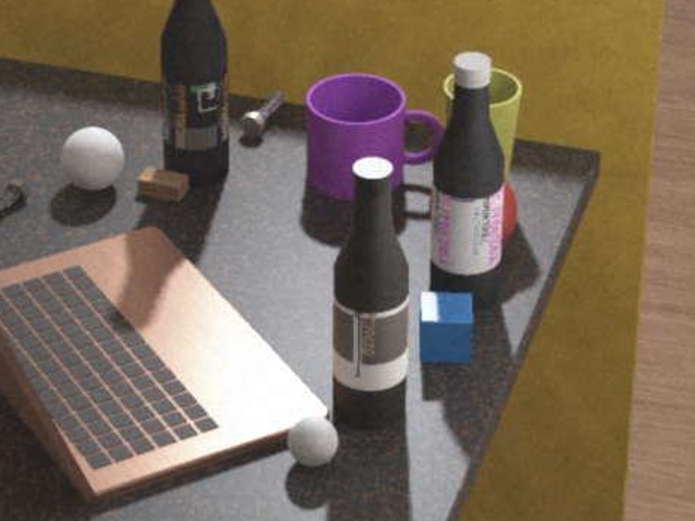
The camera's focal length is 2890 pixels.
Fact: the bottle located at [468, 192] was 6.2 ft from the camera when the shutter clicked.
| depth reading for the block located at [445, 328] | 6.2 ft |
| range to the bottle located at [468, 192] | 6.2 ft |
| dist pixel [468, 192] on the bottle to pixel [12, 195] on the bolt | 1.1 ft |
